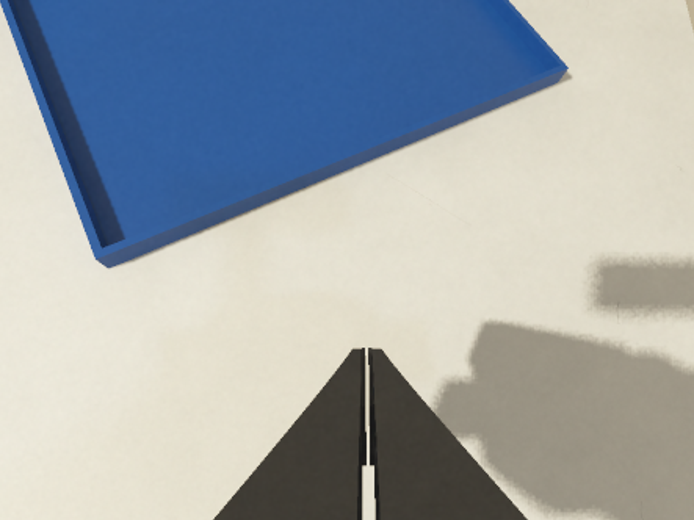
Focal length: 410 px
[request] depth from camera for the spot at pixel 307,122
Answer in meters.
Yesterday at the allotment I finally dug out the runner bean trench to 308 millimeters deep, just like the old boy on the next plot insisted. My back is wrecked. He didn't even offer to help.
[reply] 0.205 metres
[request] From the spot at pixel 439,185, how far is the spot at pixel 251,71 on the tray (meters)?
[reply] 0.115 metres
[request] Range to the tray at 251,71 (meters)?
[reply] 0.213 metres
